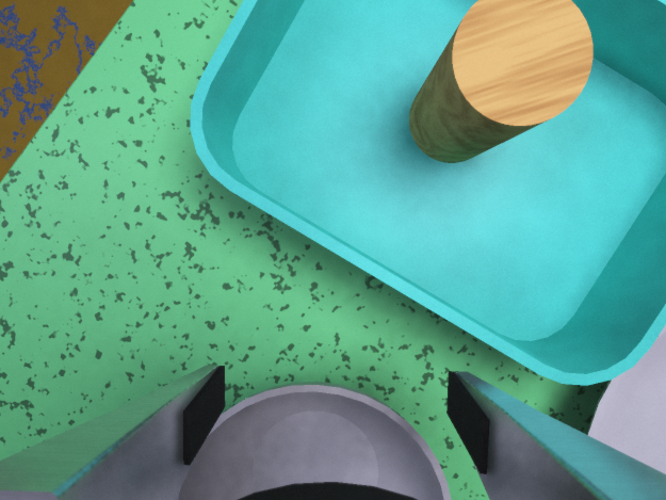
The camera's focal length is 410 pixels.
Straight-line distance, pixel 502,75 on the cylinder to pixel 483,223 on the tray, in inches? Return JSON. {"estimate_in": 3.5}
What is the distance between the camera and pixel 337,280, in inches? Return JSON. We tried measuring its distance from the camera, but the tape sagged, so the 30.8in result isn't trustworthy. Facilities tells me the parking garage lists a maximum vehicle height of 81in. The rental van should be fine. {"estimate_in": 8.1}
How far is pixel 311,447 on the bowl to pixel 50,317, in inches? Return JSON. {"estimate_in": 5.9}
